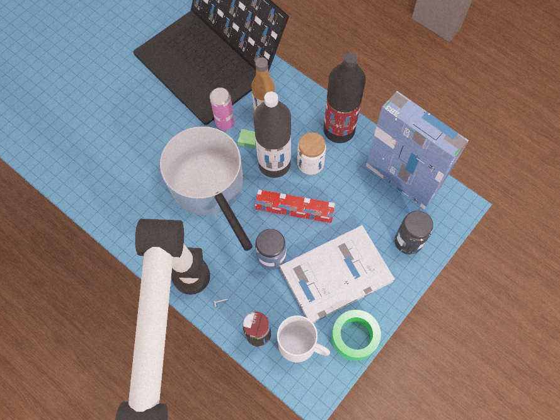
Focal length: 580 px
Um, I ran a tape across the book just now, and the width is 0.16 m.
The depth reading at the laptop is 1.66 m.
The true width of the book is 0.16 m.
